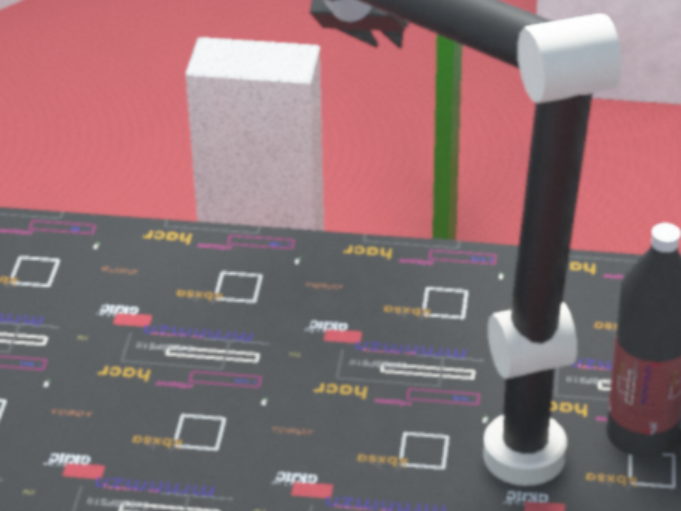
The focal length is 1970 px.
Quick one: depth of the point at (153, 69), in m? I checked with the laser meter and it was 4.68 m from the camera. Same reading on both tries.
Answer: The camera is 4.68 m from the point at (153, 69).
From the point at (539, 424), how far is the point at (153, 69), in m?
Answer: I get 2.57 m.
